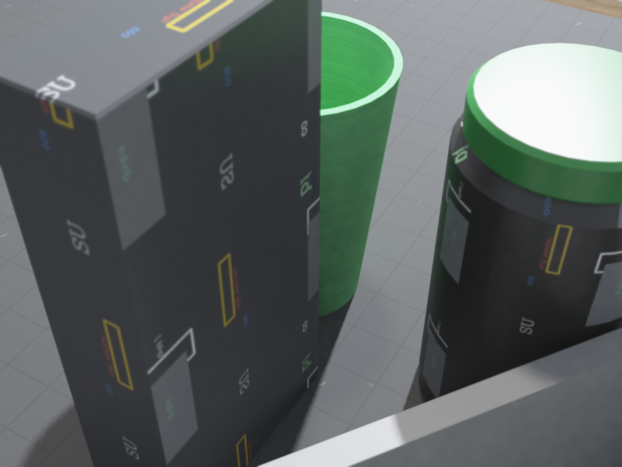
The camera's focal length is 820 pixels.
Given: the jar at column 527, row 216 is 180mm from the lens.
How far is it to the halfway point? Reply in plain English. That comes to 90mm.
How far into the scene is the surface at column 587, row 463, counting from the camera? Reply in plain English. Depth: 223mm.
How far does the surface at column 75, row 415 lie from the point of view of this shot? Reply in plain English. That's 248mm.
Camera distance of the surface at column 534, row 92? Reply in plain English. 190mm from the camera.
